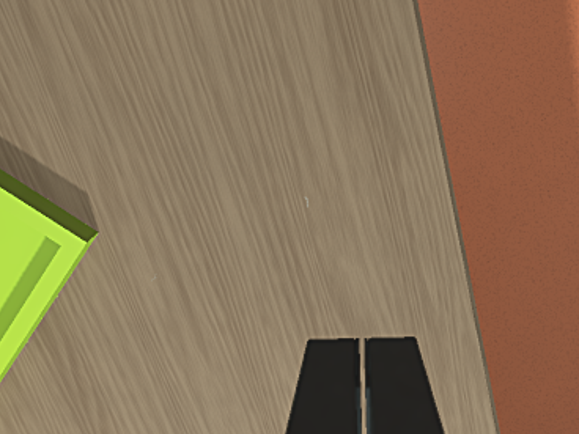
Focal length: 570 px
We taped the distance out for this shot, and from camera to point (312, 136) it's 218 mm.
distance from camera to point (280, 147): 221 mm.
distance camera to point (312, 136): 218 mm.
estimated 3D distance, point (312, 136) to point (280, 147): 13 mm.
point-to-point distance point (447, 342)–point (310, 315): 60 mm.
